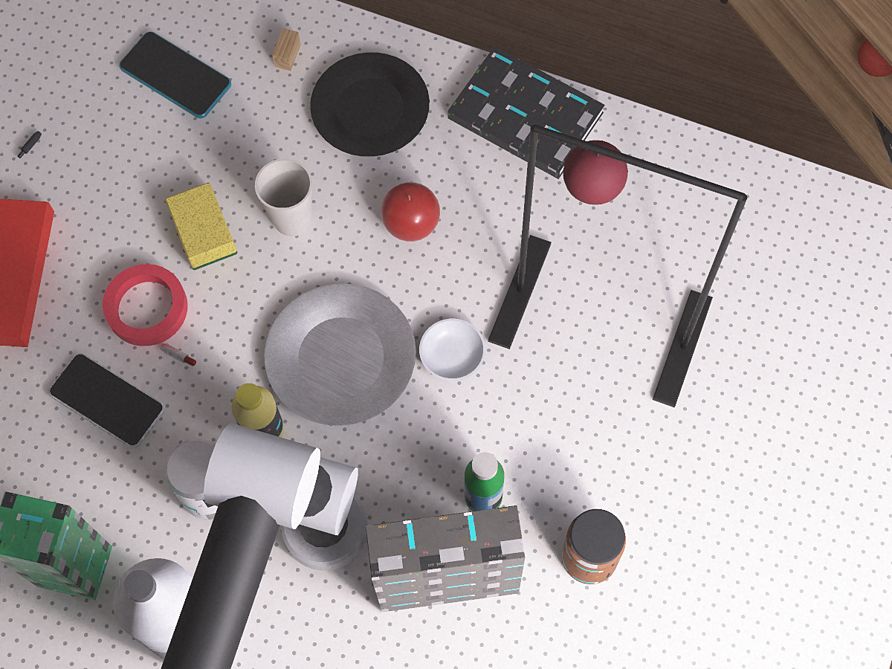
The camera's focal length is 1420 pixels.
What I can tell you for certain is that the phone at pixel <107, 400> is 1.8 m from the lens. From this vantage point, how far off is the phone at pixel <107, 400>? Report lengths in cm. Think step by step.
Depth = 180.0 cm, as given
No estimate is needed, so the answer is 180.0 cm.
